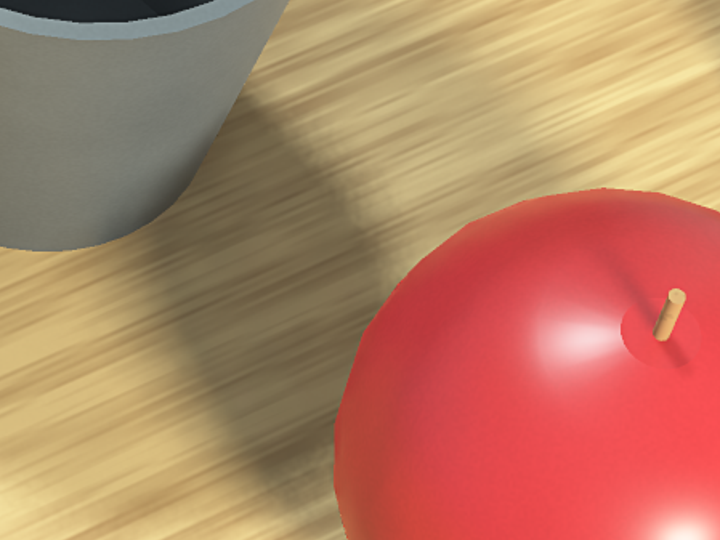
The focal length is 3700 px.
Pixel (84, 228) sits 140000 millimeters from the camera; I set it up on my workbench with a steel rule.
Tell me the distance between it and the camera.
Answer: I think there's been a mix-up: it looks like 596 millimeters, not 140000 millimeters.
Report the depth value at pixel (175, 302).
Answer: 602 millimeters from the camera.
